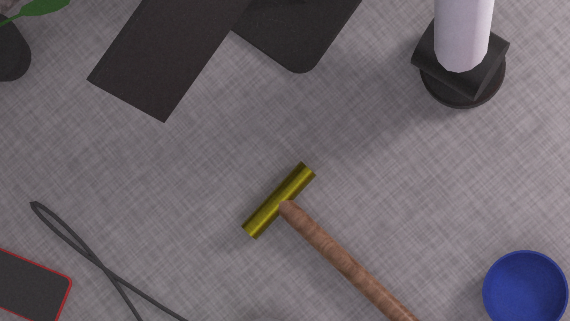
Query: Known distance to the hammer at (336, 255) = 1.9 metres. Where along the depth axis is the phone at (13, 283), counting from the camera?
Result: Approx. 1.98 metres.
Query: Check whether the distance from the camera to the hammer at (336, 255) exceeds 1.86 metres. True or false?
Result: True.
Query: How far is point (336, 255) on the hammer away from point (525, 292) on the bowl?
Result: Approx. 0.24 metres.
